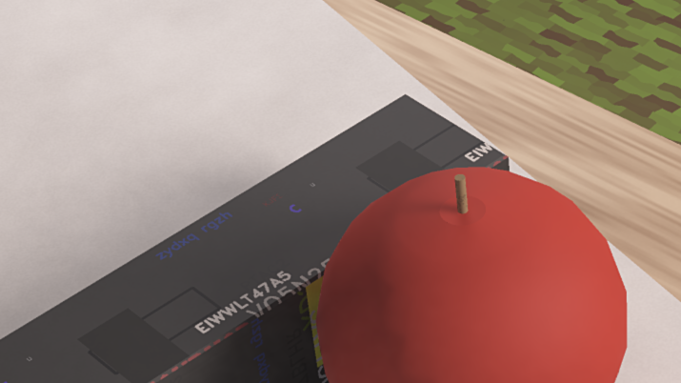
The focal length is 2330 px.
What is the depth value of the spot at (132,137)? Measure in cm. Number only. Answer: 71.2
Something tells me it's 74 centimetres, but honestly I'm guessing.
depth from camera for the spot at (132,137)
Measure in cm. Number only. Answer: 71.2
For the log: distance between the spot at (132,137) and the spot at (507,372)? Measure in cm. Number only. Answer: 20.6
